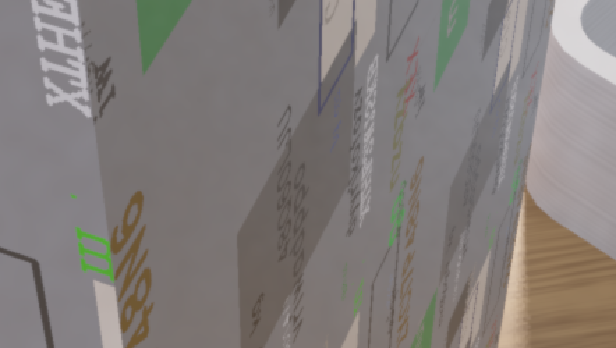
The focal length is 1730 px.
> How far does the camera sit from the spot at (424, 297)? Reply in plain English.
It's roughly 316 millimetres from the lens.
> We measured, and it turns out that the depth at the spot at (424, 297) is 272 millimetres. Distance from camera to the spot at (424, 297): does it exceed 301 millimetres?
No
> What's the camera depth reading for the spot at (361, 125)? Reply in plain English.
That's 194 millimetres.
